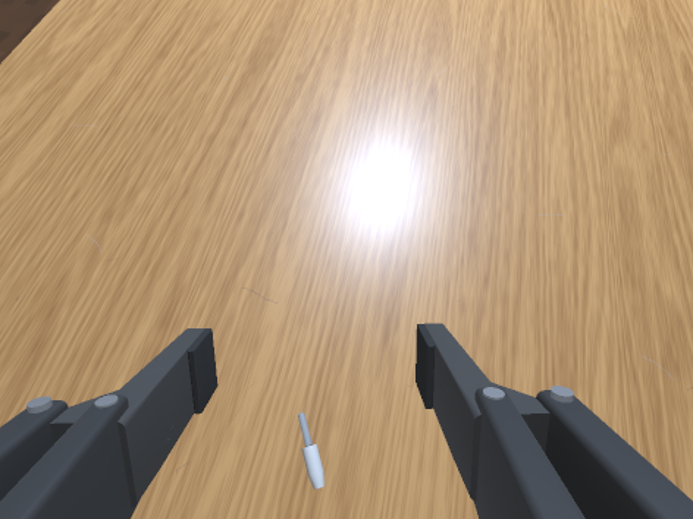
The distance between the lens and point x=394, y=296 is 0.27 metres.
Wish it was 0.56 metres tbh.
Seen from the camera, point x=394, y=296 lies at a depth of 0.27 metres.
